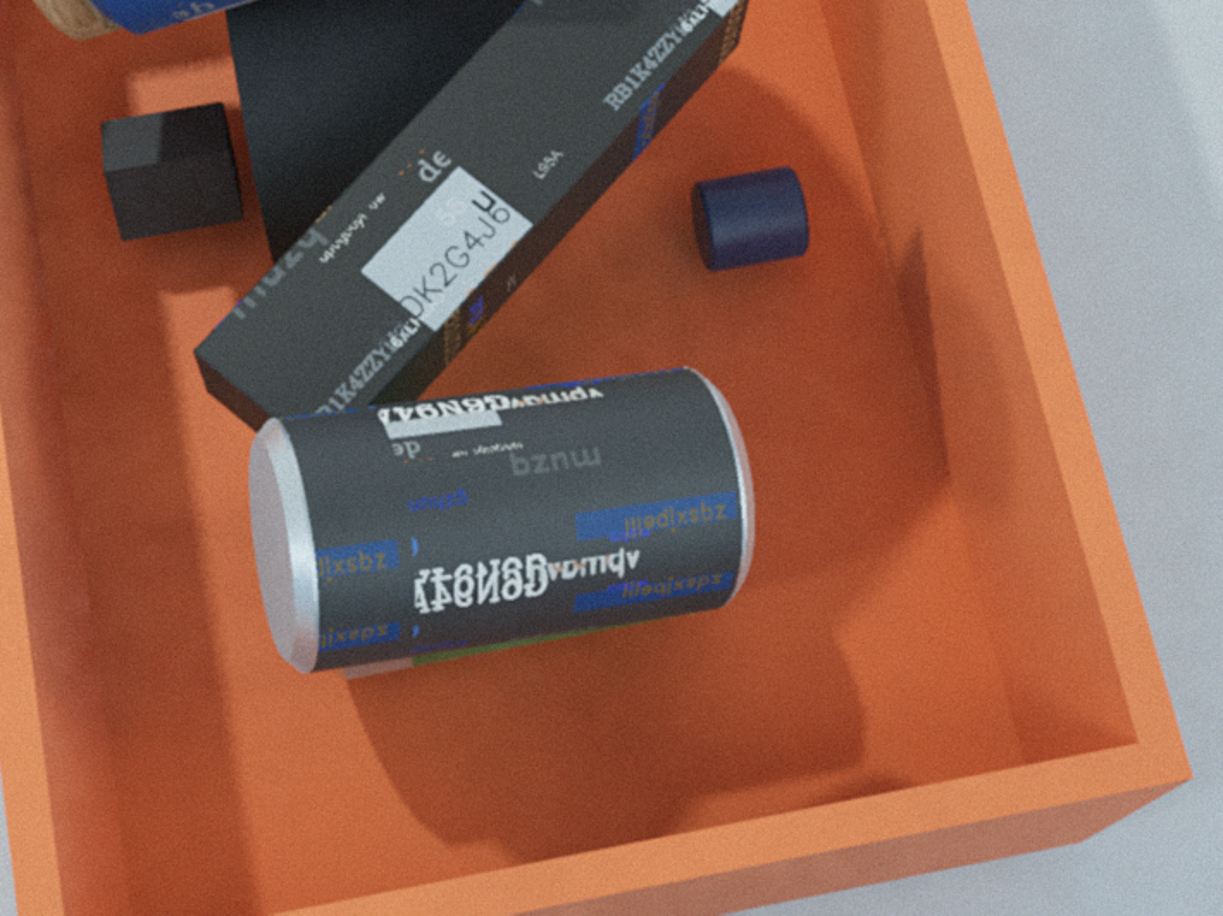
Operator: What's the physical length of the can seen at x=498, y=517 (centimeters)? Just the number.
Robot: 13
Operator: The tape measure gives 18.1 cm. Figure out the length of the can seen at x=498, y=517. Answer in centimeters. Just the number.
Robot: 18.1
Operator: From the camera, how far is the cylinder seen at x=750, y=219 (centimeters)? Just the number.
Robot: 99.9
